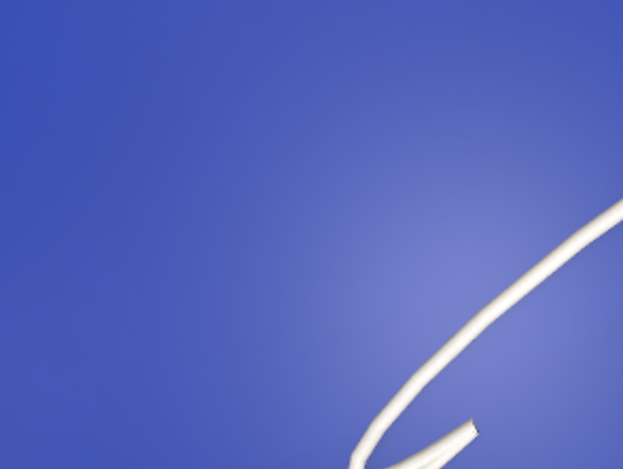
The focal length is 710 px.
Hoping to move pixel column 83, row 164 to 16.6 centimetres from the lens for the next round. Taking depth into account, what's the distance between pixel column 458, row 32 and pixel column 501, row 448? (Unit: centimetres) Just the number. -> 9.8
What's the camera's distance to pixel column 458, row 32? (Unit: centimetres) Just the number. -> 15.1
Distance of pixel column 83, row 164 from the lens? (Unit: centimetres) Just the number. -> 17.1
